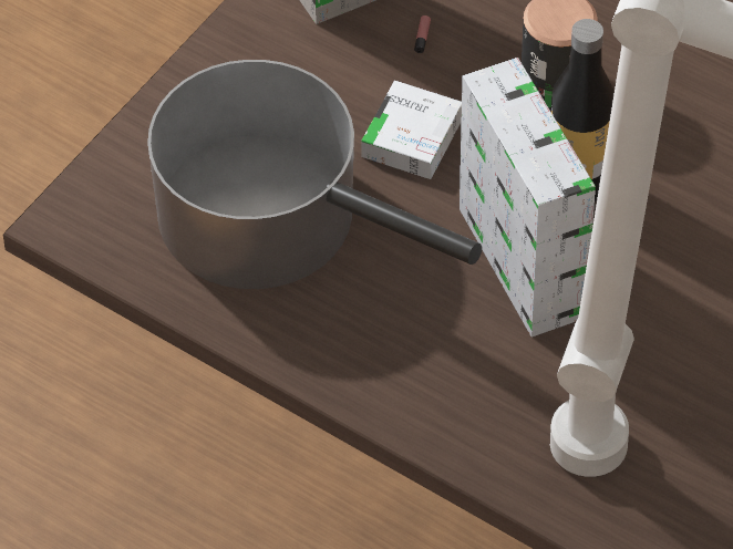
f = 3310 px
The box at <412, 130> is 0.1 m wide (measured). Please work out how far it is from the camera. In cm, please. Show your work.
Actual size = 10.0 cm (your figure)
Edges: (374, 116), (449, 141)
Apparent size = √((449 - 374)² + (141 - 116)²) = 79 px
Distance = focal length · actual size / apparent size = 3310 · 10.0 / 79 = 419.0 cm
